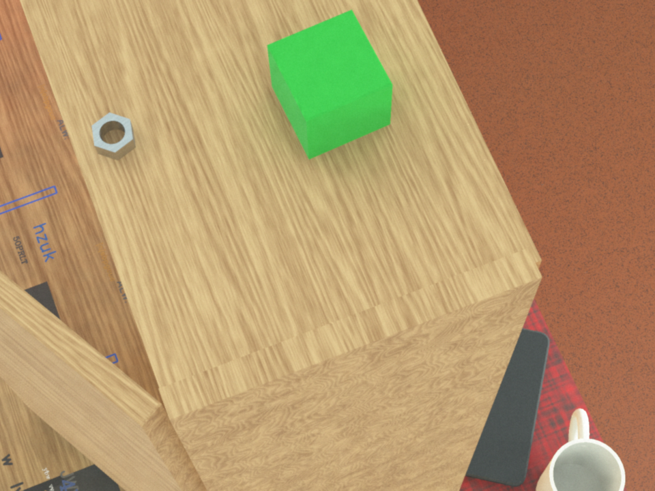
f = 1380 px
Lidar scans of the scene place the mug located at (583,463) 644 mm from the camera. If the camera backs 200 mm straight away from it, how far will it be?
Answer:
844 mm
